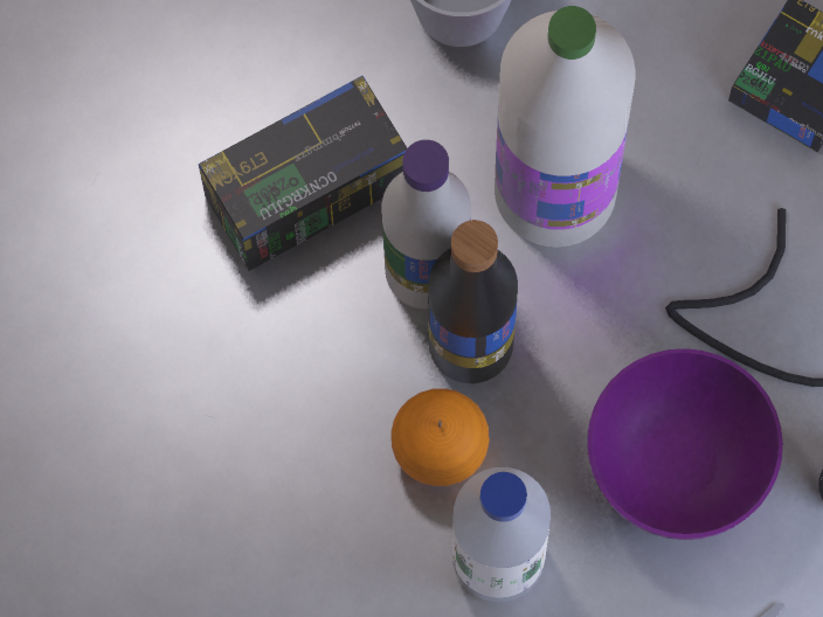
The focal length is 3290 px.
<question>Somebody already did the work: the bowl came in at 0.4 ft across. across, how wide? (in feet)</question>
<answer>0.4 ft wide.</answer>
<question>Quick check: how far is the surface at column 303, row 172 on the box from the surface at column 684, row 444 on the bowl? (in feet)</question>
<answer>I get 1 ft.</answer>
